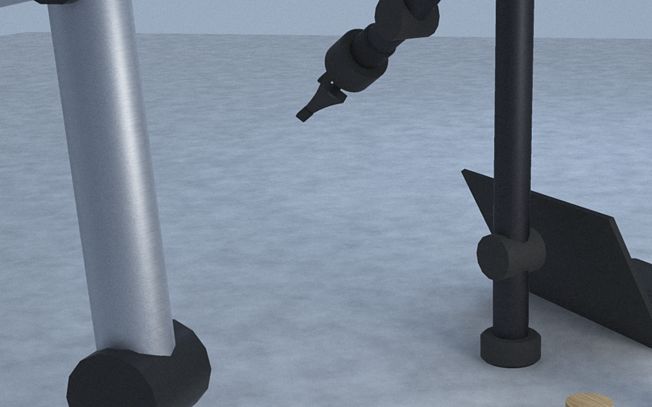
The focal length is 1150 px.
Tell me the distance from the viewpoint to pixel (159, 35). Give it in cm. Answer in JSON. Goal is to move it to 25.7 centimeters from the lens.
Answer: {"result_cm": 656.6}
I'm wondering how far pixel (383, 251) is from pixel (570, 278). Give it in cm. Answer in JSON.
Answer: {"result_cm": 48.2}
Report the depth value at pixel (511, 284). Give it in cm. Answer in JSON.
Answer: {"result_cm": 149.2}
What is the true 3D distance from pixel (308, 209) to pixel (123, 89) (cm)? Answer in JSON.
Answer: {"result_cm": 133.4}
